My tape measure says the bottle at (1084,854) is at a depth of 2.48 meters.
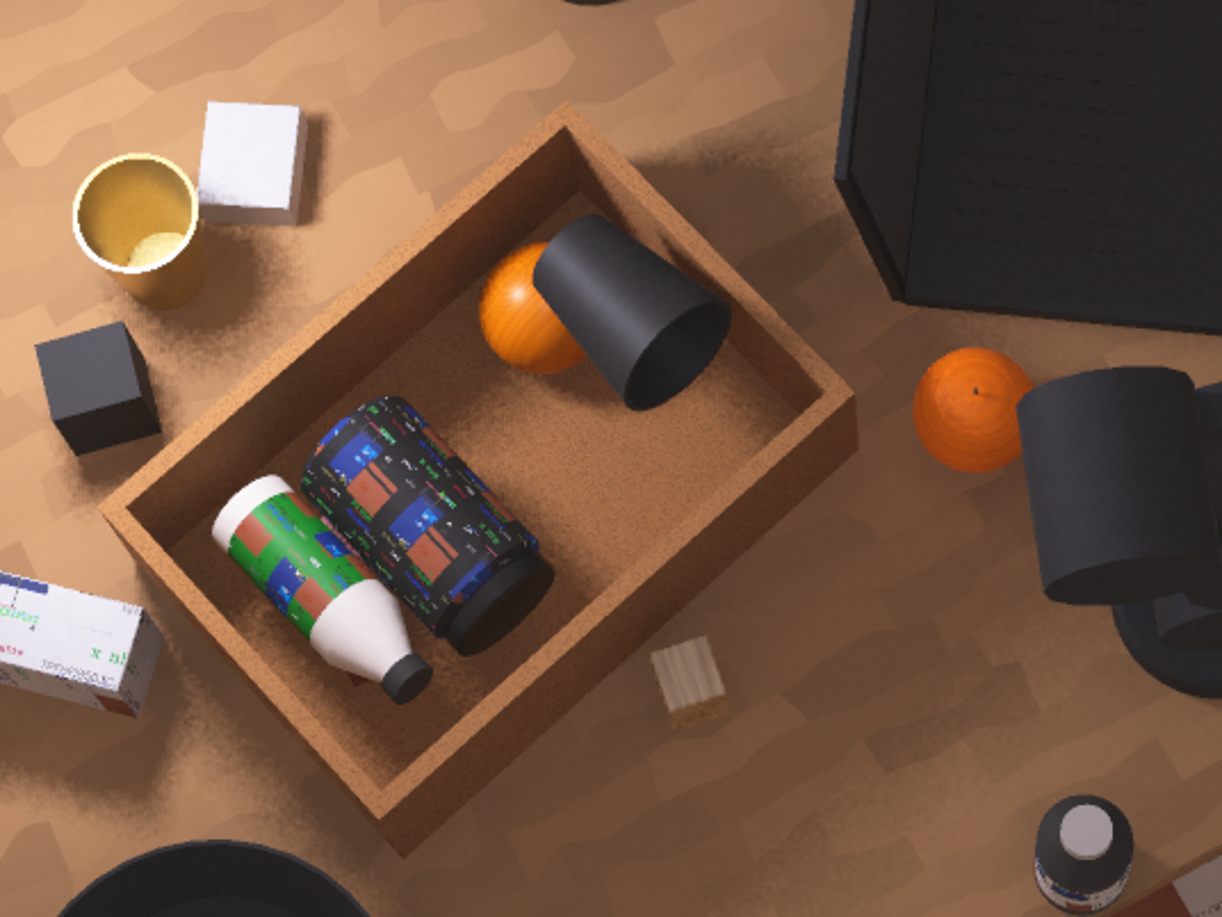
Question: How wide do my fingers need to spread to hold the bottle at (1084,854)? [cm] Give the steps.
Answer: Depth ≈ 248.0 cm, as given
Edges: (1035, 849), (1130, 859)
Apparent span = √((1130 − 1035)² + (859 − 849)²) = 96 px
Focal length ≈ 4260 px
Actual span = depth × apparent span ÷ focal length = 248.0 × 96 ÷ 4260 = 5.6 cm
